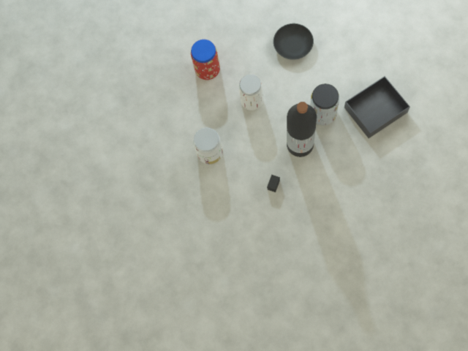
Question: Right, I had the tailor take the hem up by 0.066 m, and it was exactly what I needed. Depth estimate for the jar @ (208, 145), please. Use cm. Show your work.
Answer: Actual size ≈ 8.1 cm
Endpoints: (195, 150), (220, 141)
Apparent size = √((220 - 195)² + (150 - 141)²) = 27 px
Focal length ≈ 720 px
Distance from the camera = focal length × actual size / apparent size = 720 × 8.1 / 27 = 216.0 cm
